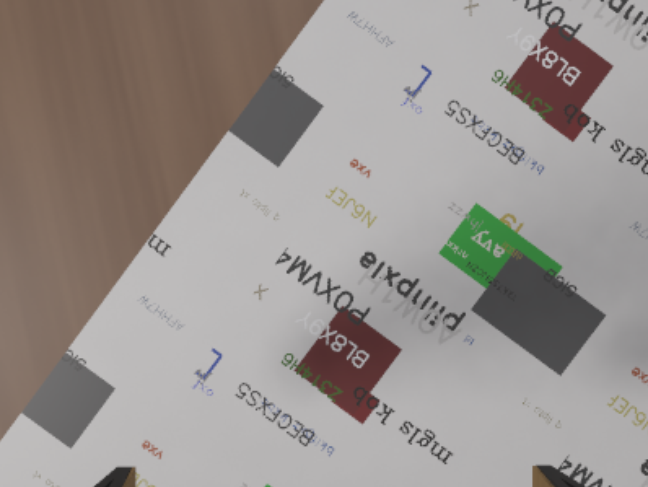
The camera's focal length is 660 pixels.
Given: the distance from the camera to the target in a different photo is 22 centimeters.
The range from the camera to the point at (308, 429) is 16 centimeters.
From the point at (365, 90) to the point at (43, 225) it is 8 centimeters.
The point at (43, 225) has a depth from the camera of 16 centimeters.
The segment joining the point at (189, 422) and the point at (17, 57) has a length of 10 centimeters.
